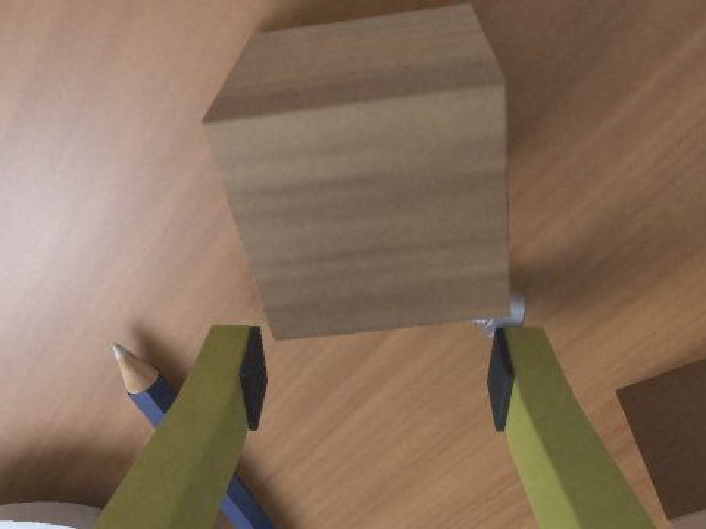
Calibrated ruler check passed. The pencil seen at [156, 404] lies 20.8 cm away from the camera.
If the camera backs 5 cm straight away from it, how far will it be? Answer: 25.8 cm
